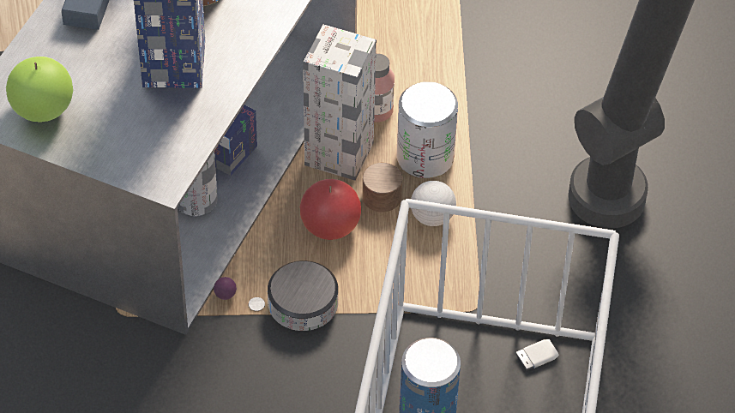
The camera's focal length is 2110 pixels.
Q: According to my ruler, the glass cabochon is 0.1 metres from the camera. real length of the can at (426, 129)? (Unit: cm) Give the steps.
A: Depth: about 264.5 cm
Endpoints: (425, 178), (429, 82)
Apparent size = sqrt((429 - 425)^2 + (178 - 82)^2) = 96 px
Real size = depth * apparent size / focal length = 264.5 * 96 / 2110 = 12.0 cm
